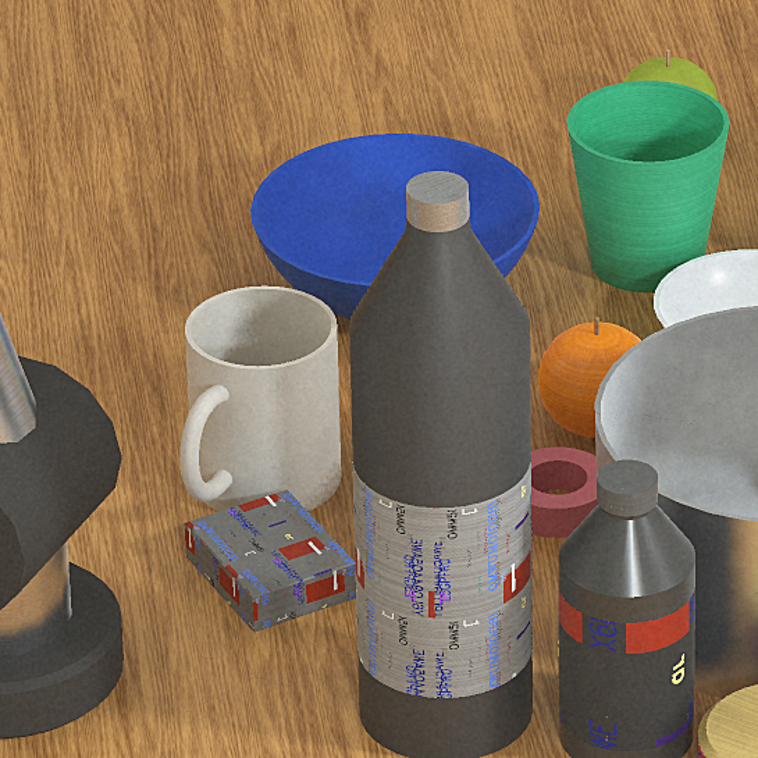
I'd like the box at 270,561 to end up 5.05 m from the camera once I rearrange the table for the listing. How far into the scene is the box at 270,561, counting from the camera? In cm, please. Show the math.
Real size ≈ 6.9 cm
Edge pixels: (208, 581), (333, 539)
Size in the image = √((333 - 208)² + (581 - 539)²) = 132 px
Focal length ≈ 5760 px
Distance from the camera = focal length × real size / size in the image = 5760 × 6.9 / 132 = 301.1 cm
